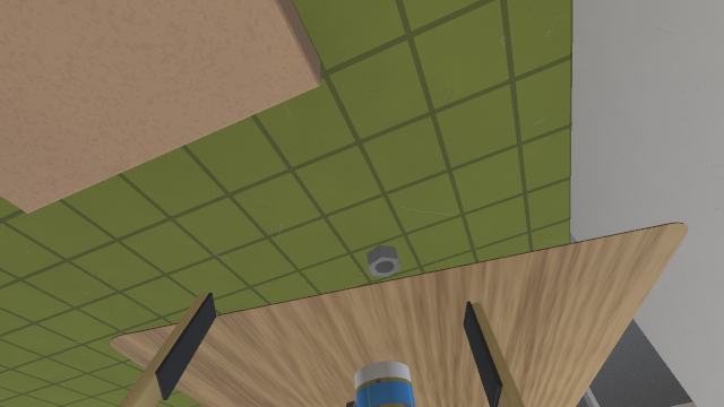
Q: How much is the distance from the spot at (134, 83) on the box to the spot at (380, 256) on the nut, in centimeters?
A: Approx. 15.4 centimeters.
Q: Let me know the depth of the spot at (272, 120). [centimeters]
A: Approx. 16.2 centimeters.
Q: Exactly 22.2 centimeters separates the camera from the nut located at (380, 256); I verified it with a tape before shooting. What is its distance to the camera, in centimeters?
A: 22.2 centimeters.
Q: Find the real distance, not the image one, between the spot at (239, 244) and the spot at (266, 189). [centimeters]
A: Approx. 4.9 centimeters.
